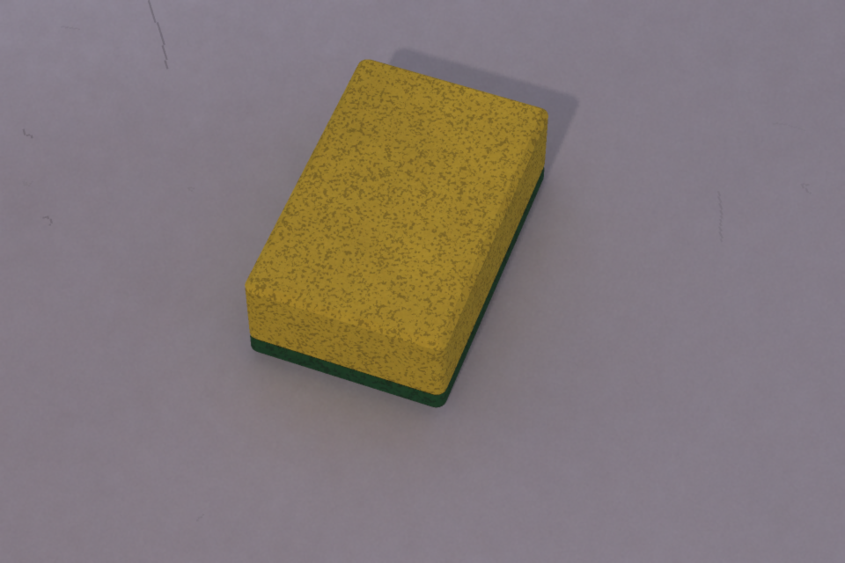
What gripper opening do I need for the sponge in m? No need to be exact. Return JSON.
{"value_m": 0.07}
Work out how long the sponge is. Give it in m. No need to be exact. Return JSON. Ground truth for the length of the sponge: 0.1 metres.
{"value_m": 0.1}
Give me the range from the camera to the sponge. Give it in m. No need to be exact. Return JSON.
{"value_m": 0.67}
